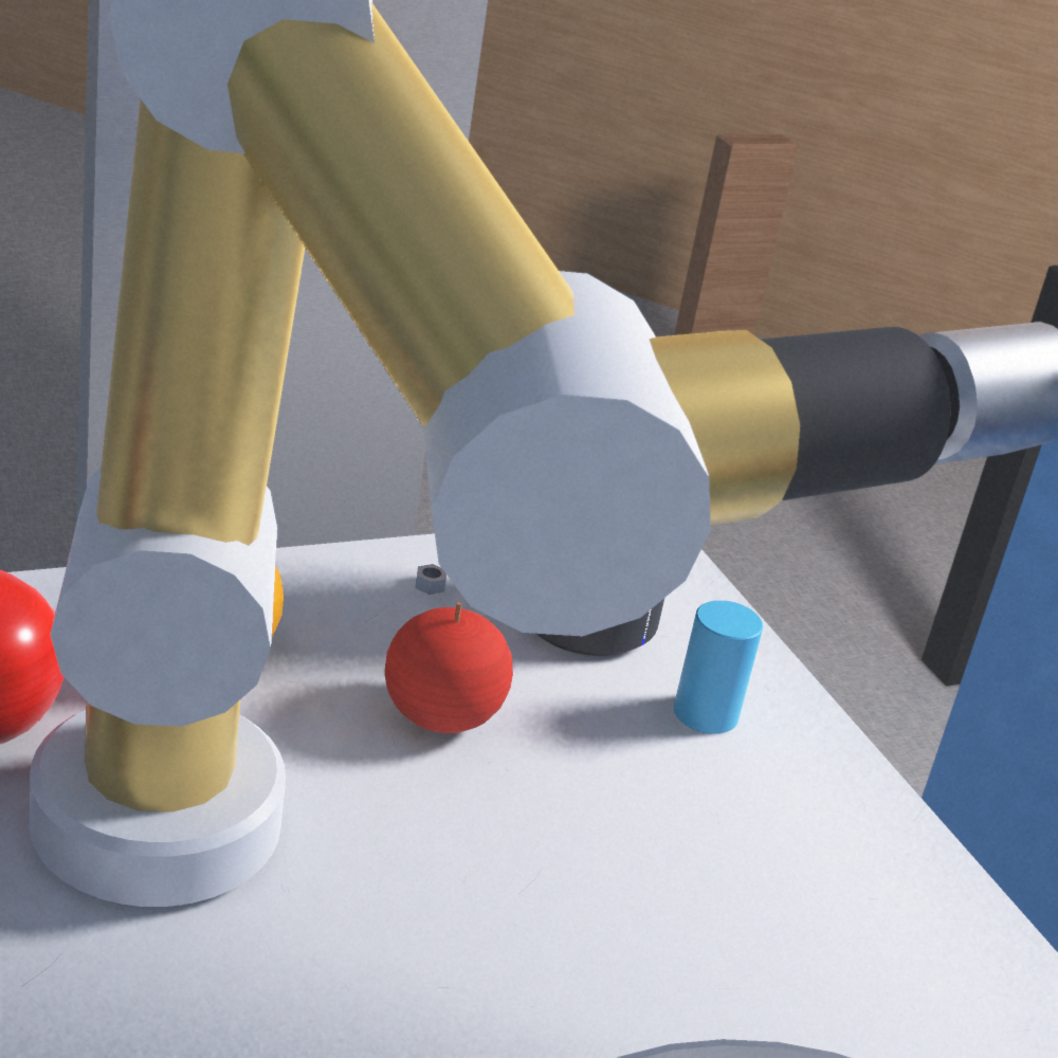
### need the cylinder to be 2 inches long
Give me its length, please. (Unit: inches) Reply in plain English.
2.6 inches or so.

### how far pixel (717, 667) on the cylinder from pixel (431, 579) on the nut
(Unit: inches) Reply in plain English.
approx 6.9 inches

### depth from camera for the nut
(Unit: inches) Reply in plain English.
That's 37.1 inches.

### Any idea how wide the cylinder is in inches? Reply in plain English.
Maybe 1.3 inches.

